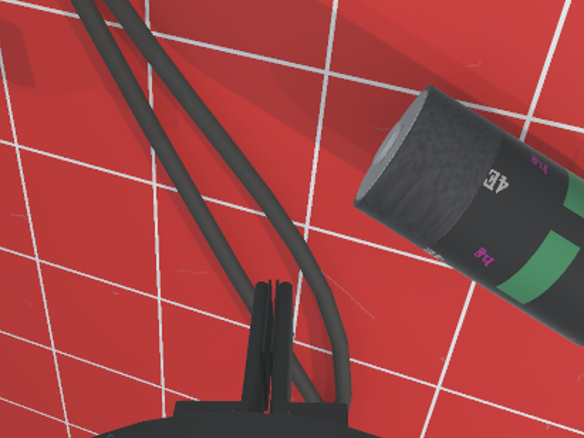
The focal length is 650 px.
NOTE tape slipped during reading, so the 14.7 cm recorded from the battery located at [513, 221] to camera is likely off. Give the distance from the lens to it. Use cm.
13.5
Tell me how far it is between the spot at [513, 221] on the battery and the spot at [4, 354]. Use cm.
23.8
